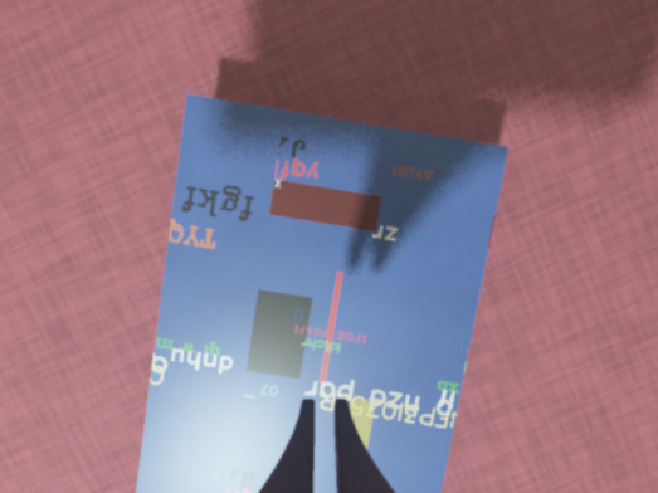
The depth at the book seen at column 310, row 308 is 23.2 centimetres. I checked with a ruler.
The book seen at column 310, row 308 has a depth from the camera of 23.2 centimetres.
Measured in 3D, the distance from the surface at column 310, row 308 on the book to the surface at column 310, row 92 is 12.1 centimetres.
